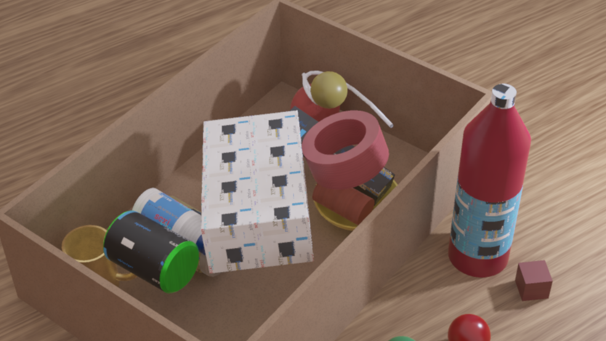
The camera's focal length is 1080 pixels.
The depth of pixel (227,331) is 148 cm.
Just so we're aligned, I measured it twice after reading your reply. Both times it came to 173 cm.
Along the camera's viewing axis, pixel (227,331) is 173 cm out.
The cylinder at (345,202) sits 183 cm from the camera.
